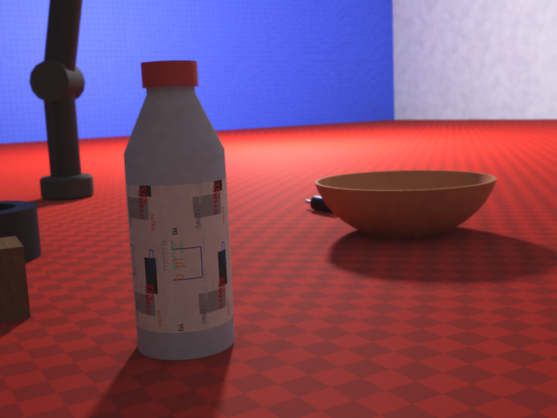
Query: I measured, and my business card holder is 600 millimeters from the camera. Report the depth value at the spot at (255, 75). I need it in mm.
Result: about 3977 millimeters
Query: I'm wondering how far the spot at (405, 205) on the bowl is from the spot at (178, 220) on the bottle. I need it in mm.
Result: about 309 millimeters
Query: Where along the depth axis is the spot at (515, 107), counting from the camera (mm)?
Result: about 3699 millimeters
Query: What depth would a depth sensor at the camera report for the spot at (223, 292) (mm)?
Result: about 378 millimeters
